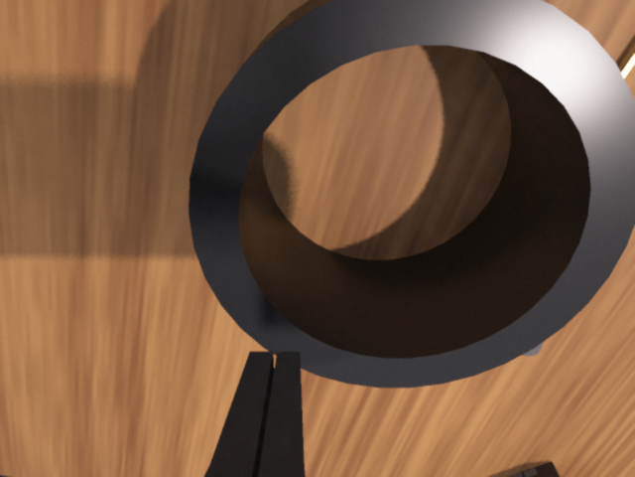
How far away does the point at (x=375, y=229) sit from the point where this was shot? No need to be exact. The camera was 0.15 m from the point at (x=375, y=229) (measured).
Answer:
0.15 m.
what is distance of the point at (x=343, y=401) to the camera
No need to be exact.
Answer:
Approximately 0.19 m.
